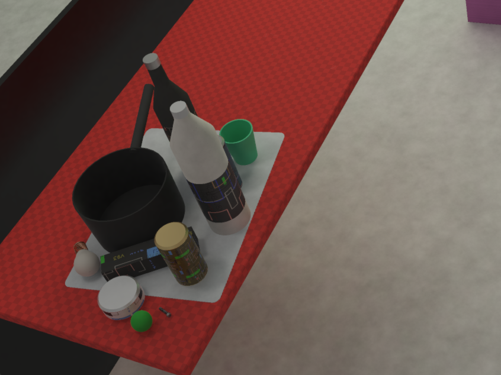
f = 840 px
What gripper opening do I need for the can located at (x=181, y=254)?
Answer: ~0.2 feet.
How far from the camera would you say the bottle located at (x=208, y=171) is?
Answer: ~5.1 feet.
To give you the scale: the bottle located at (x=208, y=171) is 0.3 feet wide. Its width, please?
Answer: 0.3 feet.
